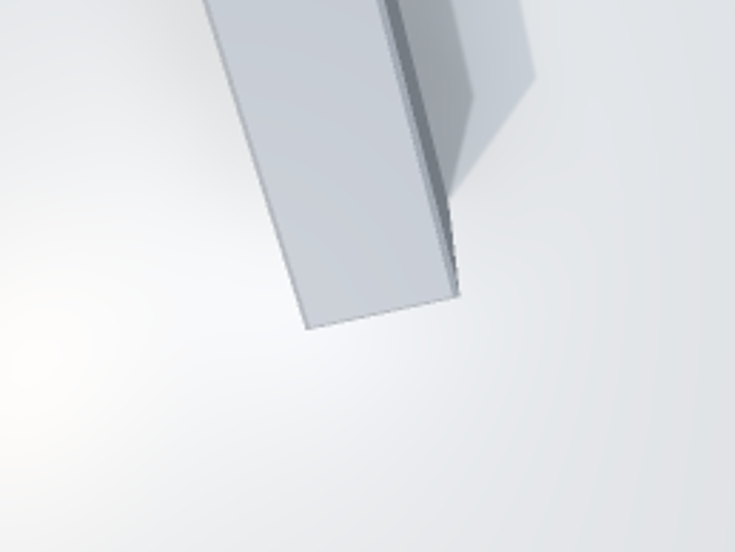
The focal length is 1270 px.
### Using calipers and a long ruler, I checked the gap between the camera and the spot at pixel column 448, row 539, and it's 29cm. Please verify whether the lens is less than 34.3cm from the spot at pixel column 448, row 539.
Yes

